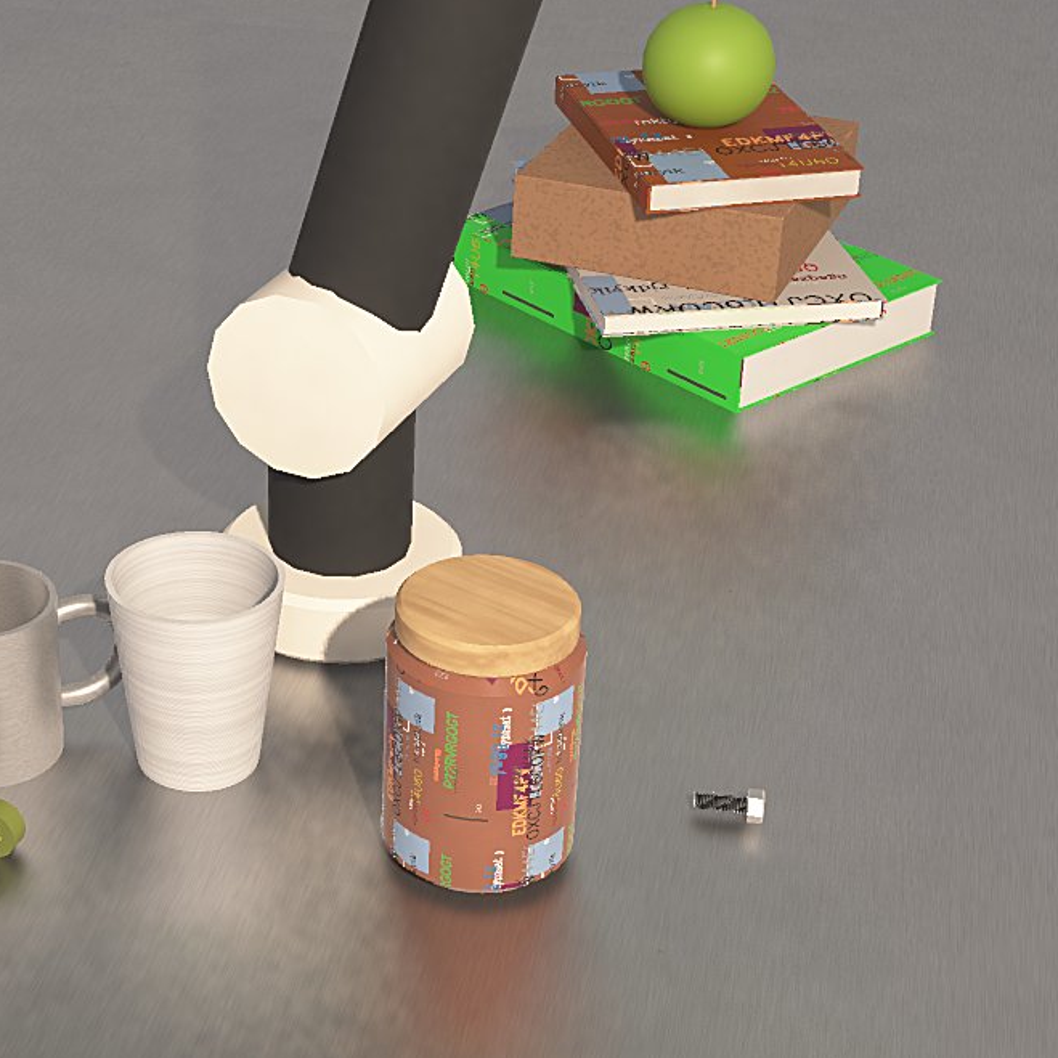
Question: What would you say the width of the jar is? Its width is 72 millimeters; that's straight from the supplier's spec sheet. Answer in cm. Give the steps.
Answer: Actual size = 7.2 cm (as stated)
There's nothing to calculate: the width is 7.2 cm.
